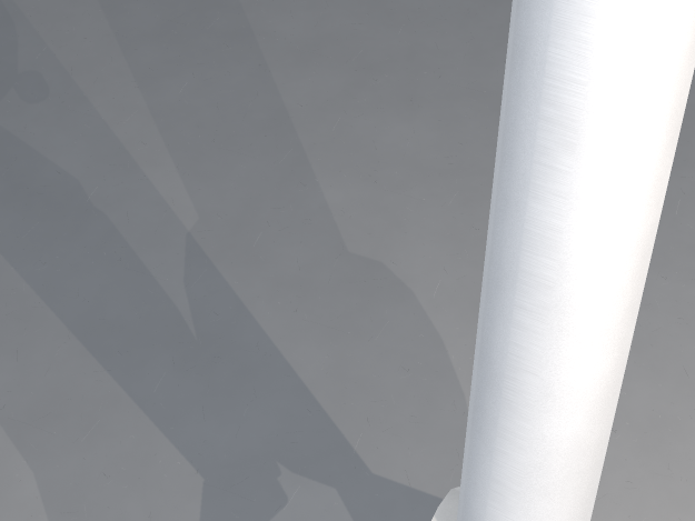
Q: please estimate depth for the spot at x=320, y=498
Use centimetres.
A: 73.5 centimeters.
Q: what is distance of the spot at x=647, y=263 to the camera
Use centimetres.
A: 39.9 centimeters or so.
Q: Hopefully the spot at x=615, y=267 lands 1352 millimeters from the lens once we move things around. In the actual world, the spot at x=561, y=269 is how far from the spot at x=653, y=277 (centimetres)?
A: Straight line: 49.7 centimeters.
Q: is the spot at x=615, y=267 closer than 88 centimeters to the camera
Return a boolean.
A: True
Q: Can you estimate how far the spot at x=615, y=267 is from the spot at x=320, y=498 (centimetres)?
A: They're about 40 centimeters apart.
